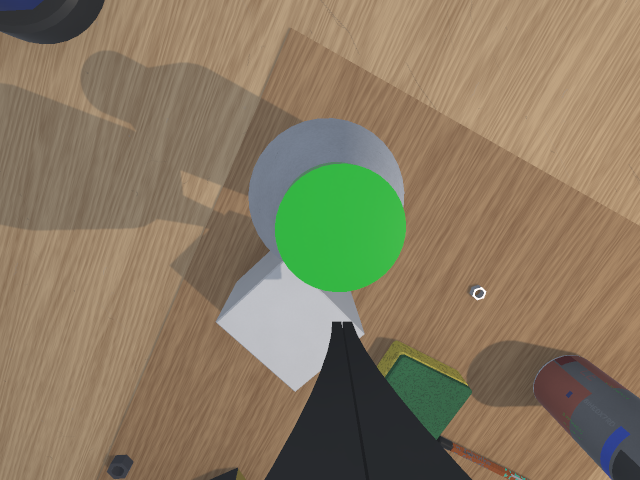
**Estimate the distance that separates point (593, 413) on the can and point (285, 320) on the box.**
approx. 0.222 metres

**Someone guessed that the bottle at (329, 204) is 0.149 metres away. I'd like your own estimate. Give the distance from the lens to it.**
approx. 0.075 metres

